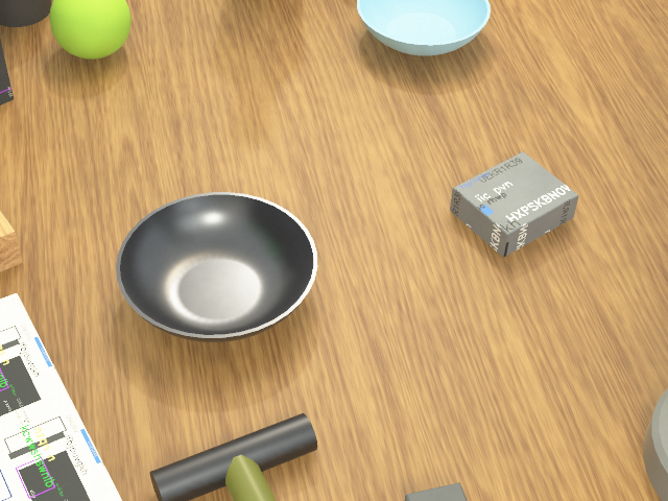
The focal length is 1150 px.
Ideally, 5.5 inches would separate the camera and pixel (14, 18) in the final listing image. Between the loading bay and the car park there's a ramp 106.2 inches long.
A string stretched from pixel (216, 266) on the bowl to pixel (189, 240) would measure 1.3 inches.
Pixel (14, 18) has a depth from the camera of 43.9 inches.
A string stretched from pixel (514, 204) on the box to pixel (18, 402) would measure 19 inches.
